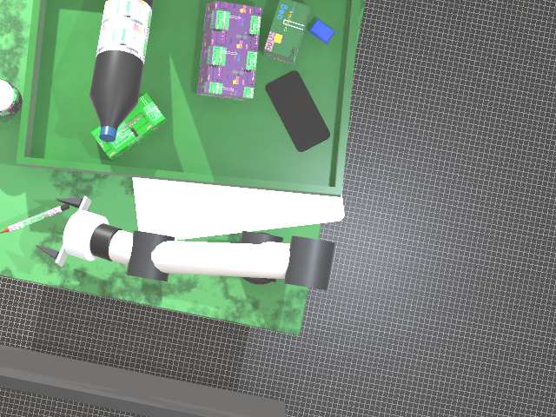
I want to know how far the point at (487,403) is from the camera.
It's about 387 centimetres away.
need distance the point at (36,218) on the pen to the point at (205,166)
33 centimetres or so.
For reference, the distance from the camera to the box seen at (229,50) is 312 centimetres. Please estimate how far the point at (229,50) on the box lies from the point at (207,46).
I get 4 centimetres.
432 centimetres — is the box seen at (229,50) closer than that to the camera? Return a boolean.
true
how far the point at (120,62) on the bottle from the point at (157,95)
I get 17 centimetres.
